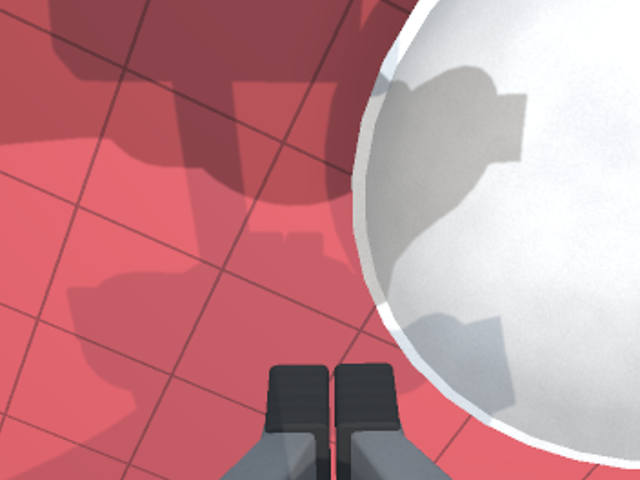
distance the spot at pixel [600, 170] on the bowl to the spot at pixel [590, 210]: 1.3 centimetres
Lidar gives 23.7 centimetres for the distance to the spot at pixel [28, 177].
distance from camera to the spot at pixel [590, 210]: 21.9 centimetres
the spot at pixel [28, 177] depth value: 23.7 centimetres
